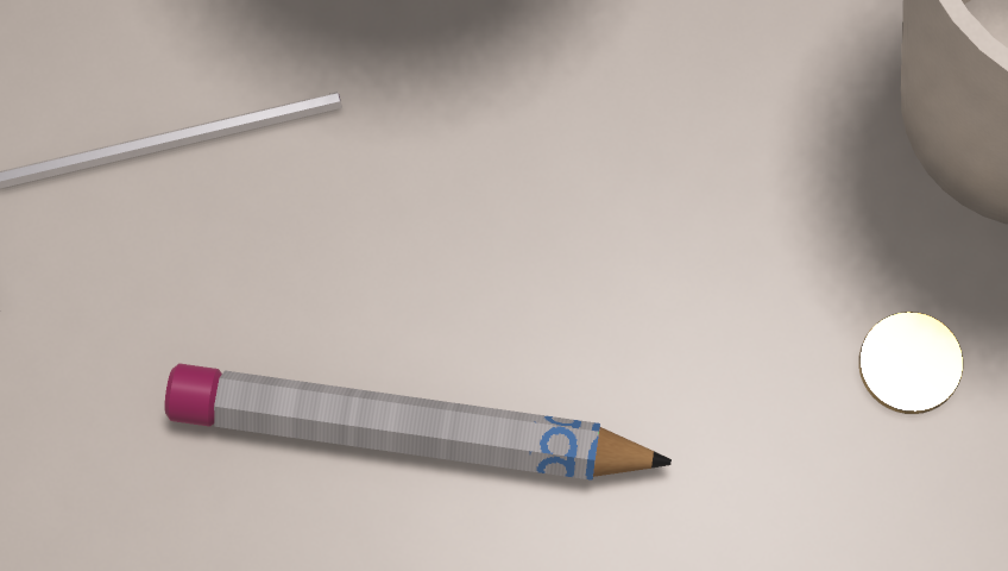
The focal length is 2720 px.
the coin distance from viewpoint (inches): 19.5
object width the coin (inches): 0.7
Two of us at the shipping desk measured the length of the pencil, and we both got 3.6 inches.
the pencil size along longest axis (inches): 3.6
